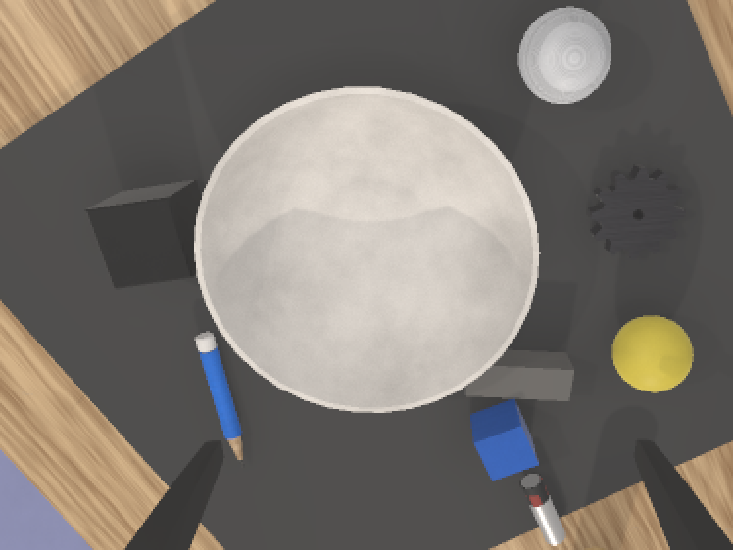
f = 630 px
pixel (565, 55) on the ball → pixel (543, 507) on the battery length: 27.5 centimetres.
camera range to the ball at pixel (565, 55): 27.3 centimetres.
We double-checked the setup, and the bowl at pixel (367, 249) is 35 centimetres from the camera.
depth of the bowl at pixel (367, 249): 35 centimetres.
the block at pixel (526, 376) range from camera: 35.1 centimetres.
